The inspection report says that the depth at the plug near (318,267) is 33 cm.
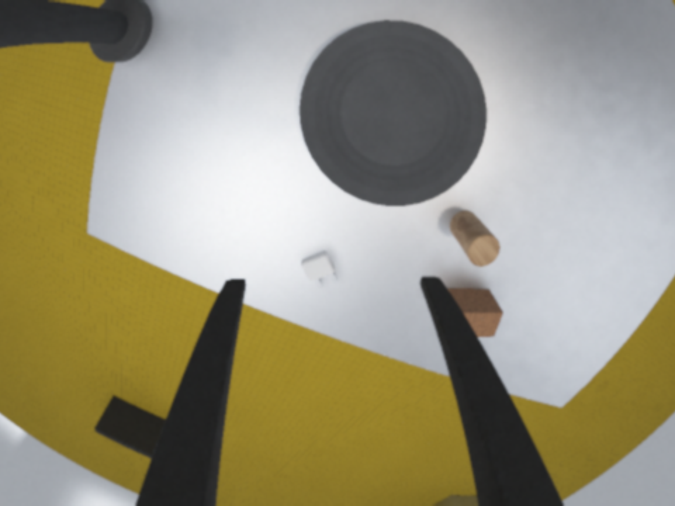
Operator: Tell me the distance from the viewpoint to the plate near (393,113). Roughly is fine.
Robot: 27 cm
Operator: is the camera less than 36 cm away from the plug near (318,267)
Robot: yes
